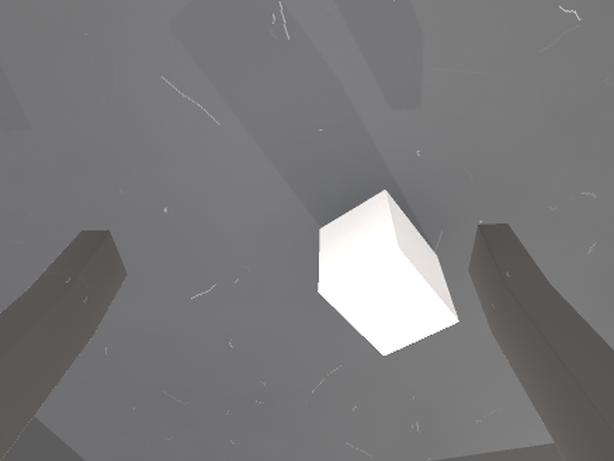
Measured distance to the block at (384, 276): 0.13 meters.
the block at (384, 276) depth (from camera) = 0.13 meters
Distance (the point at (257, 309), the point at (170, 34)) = 0.116 meters
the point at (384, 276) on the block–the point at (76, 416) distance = 0.208 meters
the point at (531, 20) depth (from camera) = 0.118 meters
